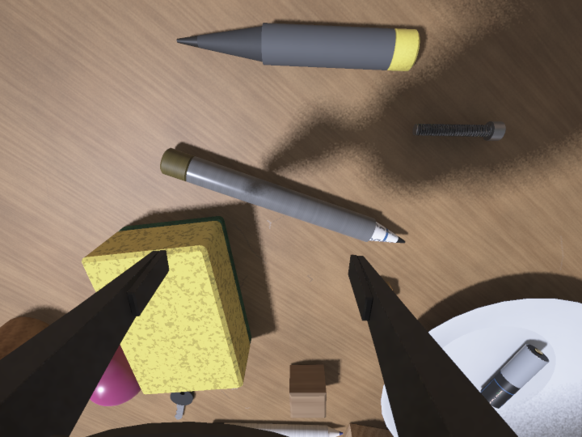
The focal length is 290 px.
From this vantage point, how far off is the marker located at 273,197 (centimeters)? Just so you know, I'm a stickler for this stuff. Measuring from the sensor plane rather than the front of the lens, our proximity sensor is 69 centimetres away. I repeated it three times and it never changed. The camera is 15.4 centimetres from the marker located at 273,197.
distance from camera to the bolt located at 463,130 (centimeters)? The camera is 14.6 centimetres from the bolt located at 463,130.
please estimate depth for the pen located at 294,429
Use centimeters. Approximately 24.1 centimetres.
